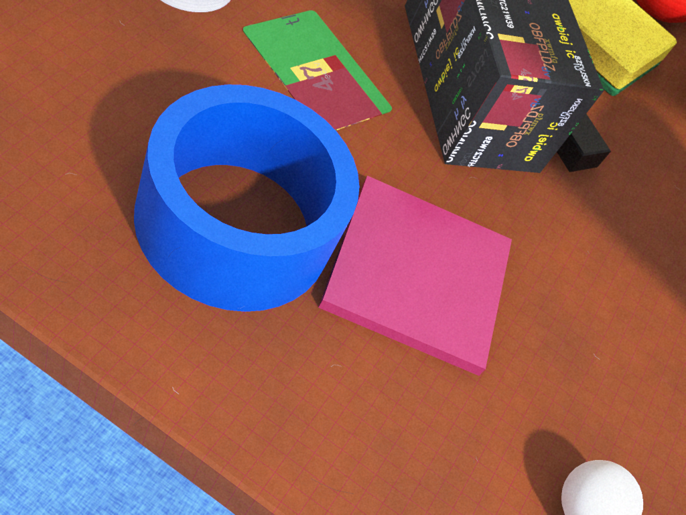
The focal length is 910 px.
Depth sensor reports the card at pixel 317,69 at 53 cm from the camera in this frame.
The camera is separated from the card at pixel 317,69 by 53 cm.
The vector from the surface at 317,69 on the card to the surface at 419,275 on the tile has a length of 14.8 cm.
